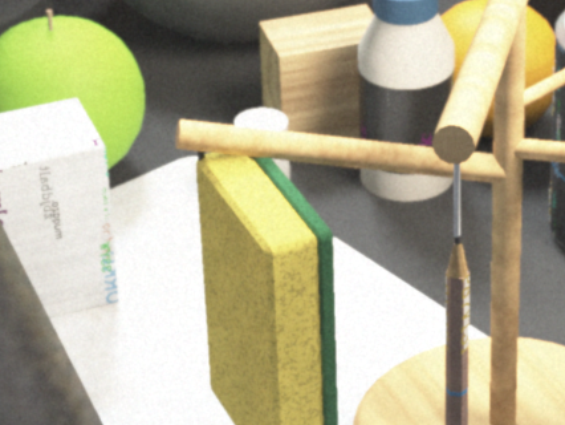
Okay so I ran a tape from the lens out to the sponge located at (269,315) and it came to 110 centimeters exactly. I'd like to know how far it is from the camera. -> 110 centimeters.
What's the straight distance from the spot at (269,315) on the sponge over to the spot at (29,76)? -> 41 centimeters.
